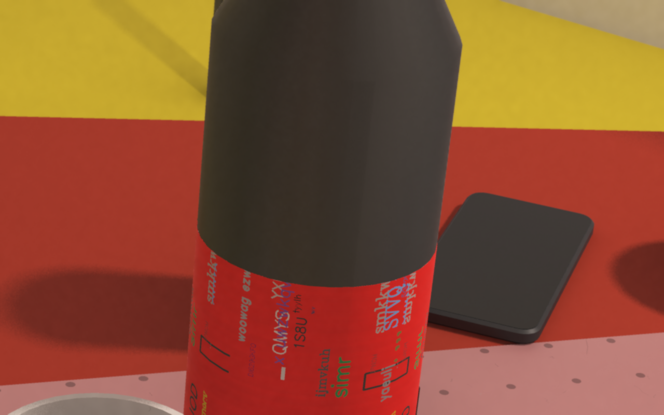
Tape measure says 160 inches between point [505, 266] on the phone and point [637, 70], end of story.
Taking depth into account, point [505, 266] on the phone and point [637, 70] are 160 inches apart.
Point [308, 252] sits 37.5 inches from the camera.
